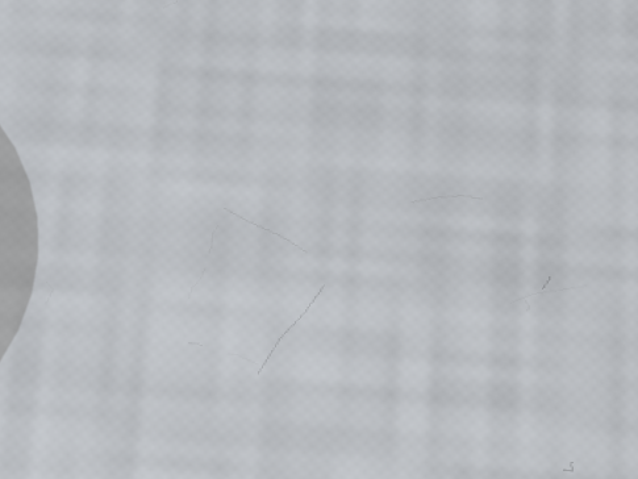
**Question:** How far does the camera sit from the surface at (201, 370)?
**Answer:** 15.7 in

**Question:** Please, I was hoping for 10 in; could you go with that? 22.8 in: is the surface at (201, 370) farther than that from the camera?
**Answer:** no

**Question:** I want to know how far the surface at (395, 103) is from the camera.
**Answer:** 16.7 in

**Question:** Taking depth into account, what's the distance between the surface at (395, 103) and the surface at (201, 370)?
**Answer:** 2.7 in

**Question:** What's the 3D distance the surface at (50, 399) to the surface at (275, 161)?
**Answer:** 2.6 in

